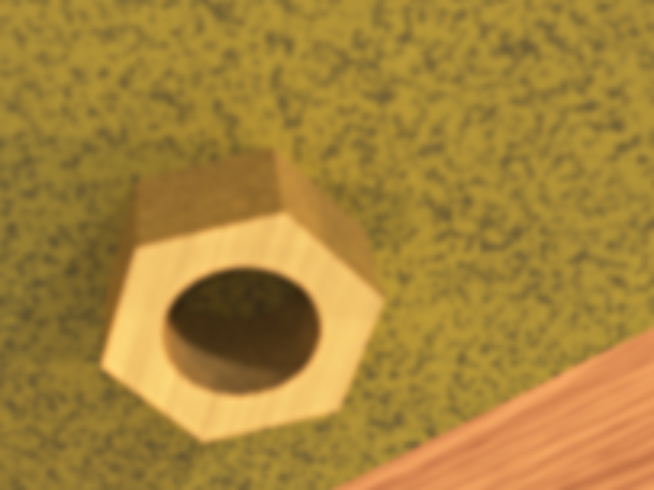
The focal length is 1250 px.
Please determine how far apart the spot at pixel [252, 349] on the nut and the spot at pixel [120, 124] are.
3.7 cm.
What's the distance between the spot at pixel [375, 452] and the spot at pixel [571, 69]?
6.8 cm.
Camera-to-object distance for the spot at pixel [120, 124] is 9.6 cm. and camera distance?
9.6 cm.
